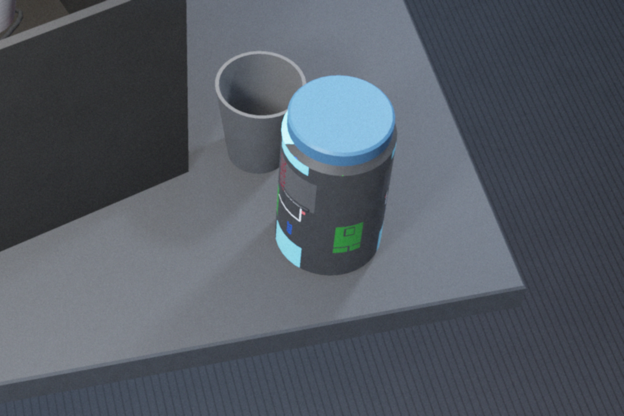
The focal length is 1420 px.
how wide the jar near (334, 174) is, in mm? Close to 84 millimeters.
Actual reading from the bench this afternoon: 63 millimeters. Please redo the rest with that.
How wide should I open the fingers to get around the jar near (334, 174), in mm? It's 63 millimeters.
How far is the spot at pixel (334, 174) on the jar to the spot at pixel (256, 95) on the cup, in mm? Straight line: 146 millimeters.
